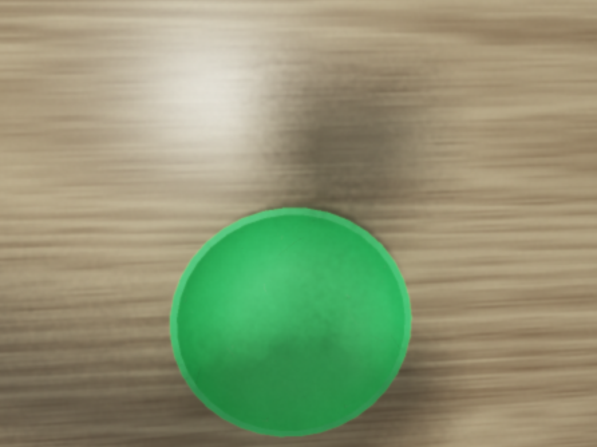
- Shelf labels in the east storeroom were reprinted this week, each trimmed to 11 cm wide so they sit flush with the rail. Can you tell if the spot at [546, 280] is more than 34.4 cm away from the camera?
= No
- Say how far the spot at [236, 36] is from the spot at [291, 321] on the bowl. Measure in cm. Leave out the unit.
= 13.6
